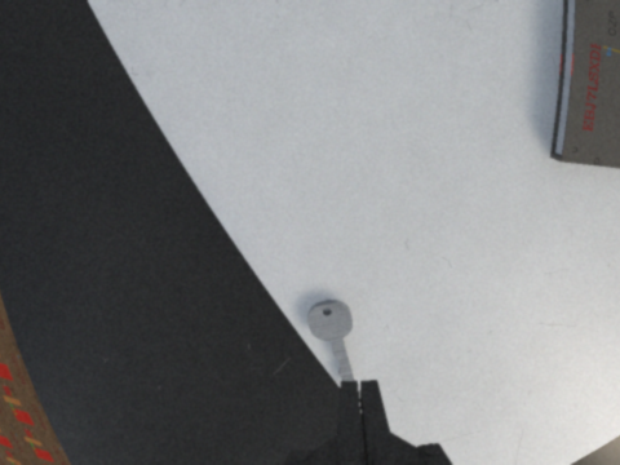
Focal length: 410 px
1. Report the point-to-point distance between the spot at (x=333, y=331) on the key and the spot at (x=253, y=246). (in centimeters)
5.3
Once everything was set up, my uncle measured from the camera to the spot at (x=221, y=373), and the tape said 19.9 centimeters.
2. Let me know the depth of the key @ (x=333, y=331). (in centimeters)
18.2
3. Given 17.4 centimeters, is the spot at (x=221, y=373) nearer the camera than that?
no
